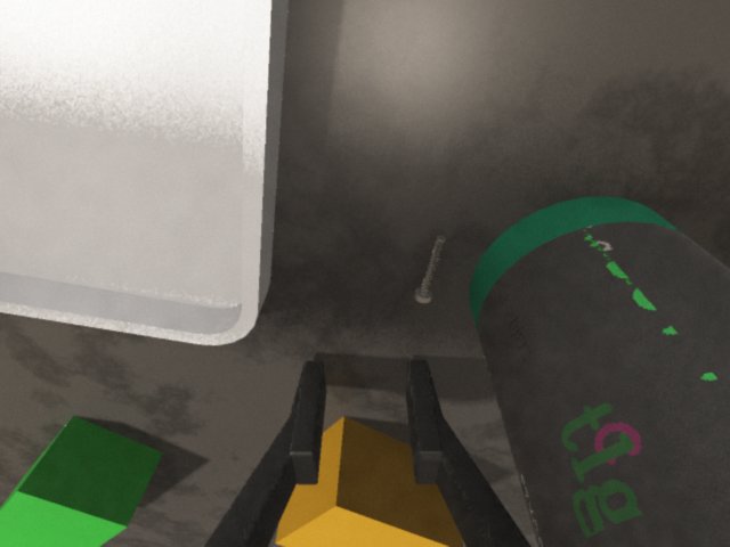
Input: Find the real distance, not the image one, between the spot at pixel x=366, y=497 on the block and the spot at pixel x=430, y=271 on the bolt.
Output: 9.8 cm.
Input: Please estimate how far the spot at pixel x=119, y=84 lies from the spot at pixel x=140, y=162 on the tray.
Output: 1.9 cm.
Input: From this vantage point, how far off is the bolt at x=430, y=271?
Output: 11.8 cm.
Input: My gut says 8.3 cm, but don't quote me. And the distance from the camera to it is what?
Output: 11.8 cm.
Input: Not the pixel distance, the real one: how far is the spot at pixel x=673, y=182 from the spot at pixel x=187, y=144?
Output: 13 cm.
